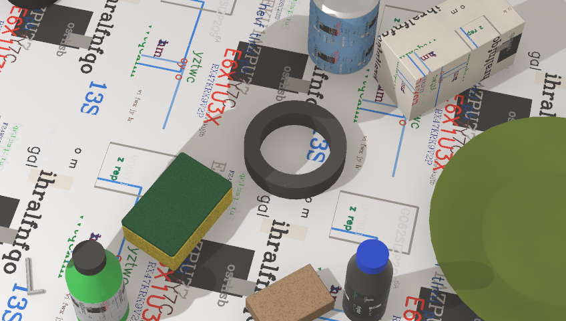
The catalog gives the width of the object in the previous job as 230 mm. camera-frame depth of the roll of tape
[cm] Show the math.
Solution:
Actual size: about 10.6 cm
Edges: (244, 149), (346, 149)
Apparent size = 346 - 244 = 102 px
Focal length: about 1260 px
Distance = focal length * actual size / apparent size = 1260 * 10.6 / 102 = 130.9 cm
